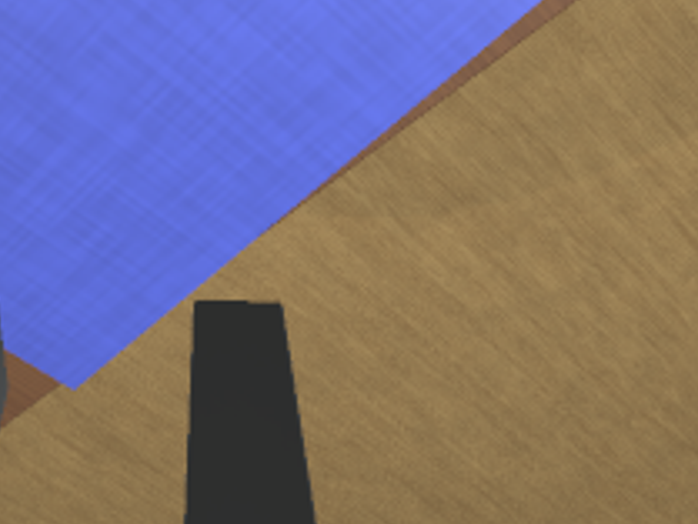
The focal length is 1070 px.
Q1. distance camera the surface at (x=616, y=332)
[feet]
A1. 5.8 feet

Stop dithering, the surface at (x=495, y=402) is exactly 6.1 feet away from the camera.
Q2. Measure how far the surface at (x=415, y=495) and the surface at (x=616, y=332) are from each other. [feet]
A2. 1.6 feet

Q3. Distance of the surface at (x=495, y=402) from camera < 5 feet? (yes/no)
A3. no

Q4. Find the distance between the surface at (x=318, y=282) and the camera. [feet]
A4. 5.4 feet

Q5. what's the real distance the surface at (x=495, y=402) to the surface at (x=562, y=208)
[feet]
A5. 1.3 feet

